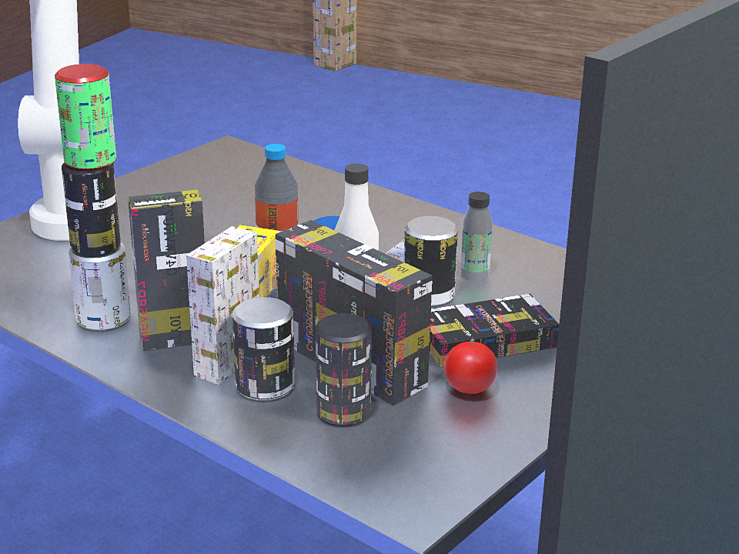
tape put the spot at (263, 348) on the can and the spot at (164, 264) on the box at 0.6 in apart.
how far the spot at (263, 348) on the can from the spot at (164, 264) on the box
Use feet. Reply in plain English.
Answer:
That 0.6 in doesn't fit this picture. I'd estimate 0.6 ft.
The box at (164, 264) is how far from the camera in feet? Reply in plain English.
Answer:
It's roughly 5.2 ft from the lens.
